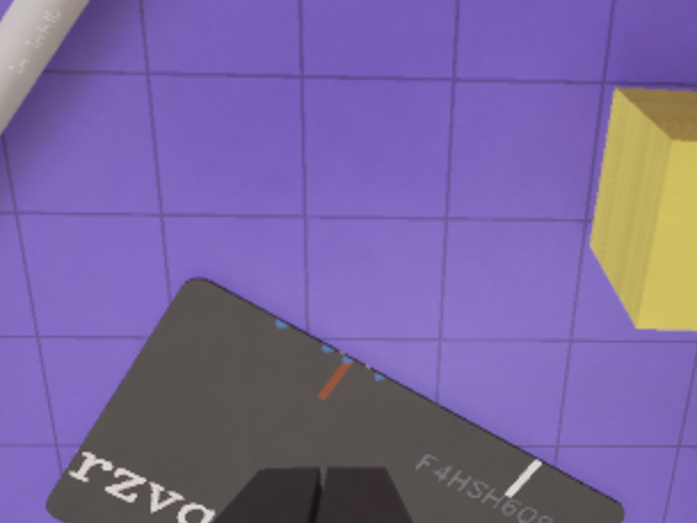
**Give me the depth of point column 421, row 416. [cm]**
13.4cm

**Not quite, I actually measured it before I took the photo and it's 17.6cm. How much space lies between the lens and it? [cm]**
17.6cm

